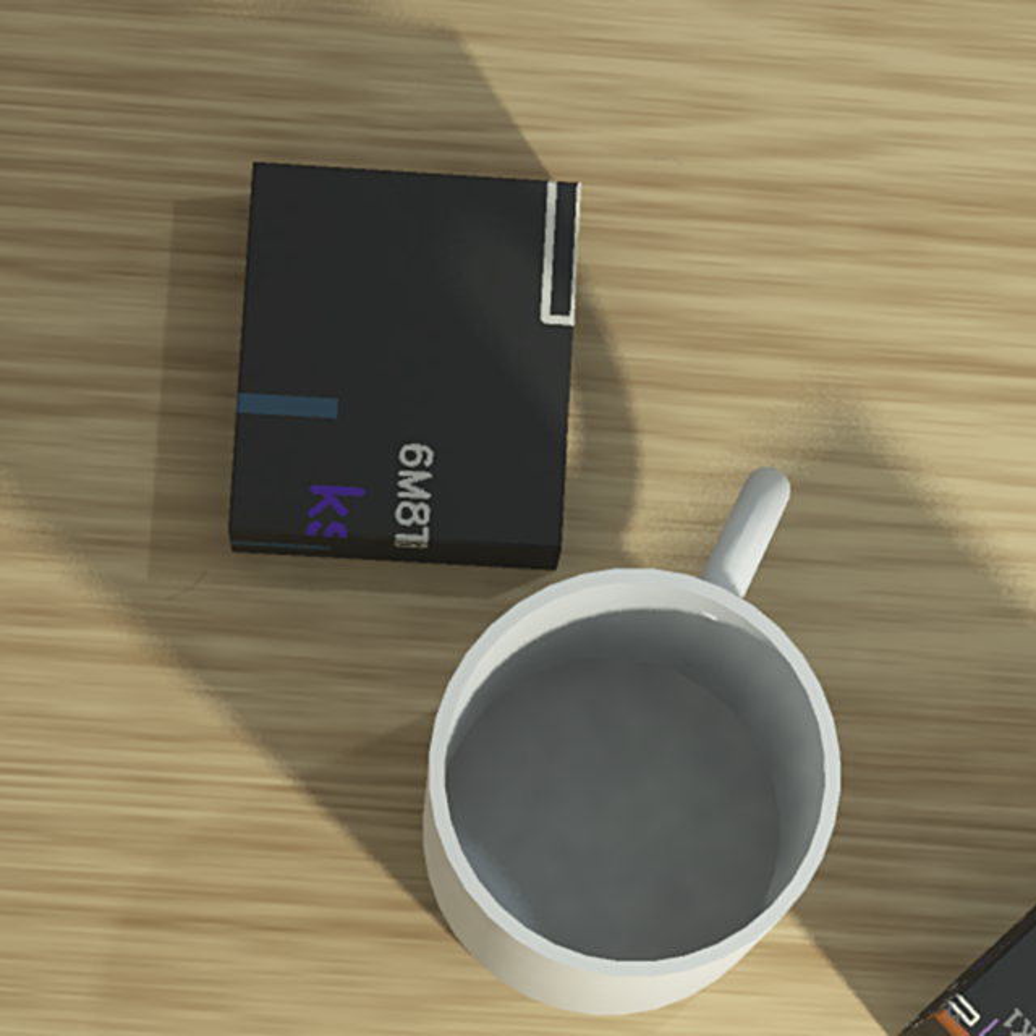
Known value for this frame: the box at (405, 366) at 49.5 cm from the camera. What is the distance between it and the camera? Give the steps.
Distance from the camera ~ 49.5 cm, as given
No estimate is needed, so the answer is 49.5 cm.
